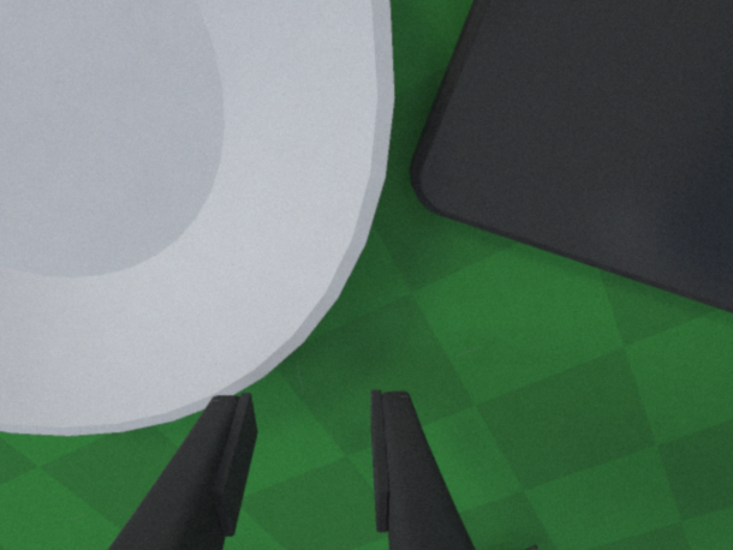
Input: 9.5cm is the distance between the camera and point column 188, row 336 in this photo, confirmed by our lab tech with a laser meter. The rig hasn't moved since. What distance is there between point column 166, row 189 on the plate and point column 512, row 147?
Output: 7.1cm.
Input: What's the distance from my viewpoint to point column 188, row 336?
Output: 9.5cm.
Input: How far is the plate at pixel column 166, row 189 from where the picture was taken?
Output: 9cm.
